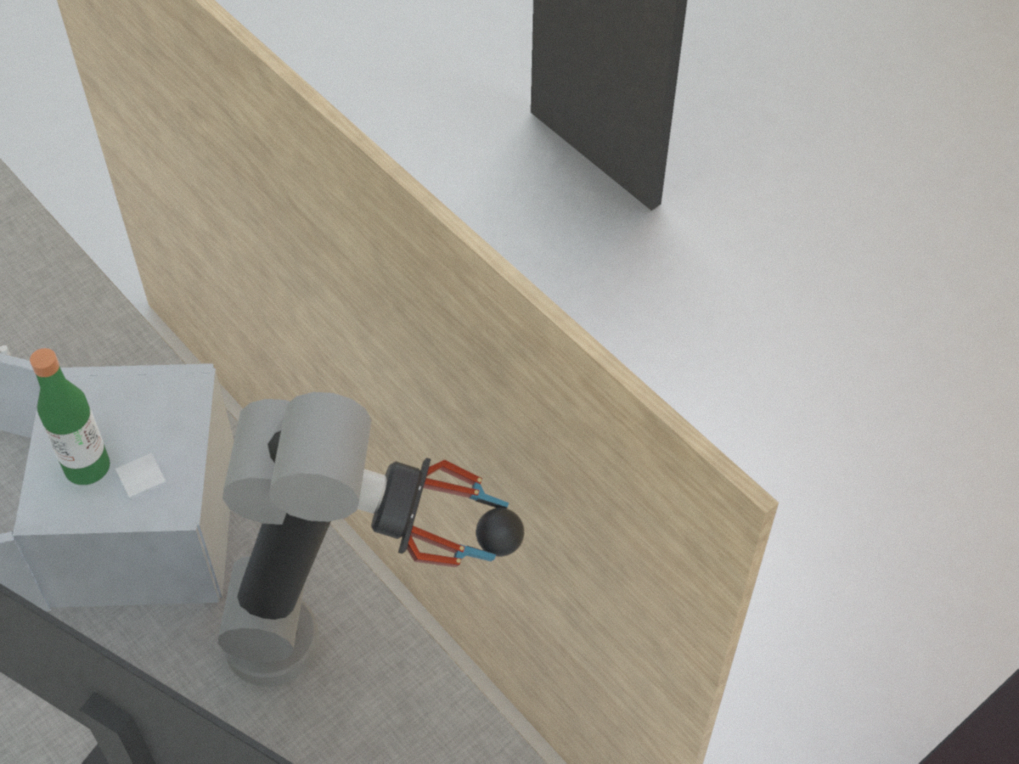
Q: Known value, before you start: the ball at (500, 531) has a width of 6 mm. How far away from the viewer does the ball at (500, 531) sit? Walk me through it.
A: 6 mm can't be right, so I'll go by the picture.
Real size ≈ 5.5 cm
Endpoints: (478, 520), (521, 542)
Size in pixels = √((521 − 478)² + (542 − 520)²) = 48 px
Focal length ≈ 1470 px
Distance from the camera = focal length × real size ÷ size in pixels = 1470 × 5.5 ÷ 48 = 168.4 cm
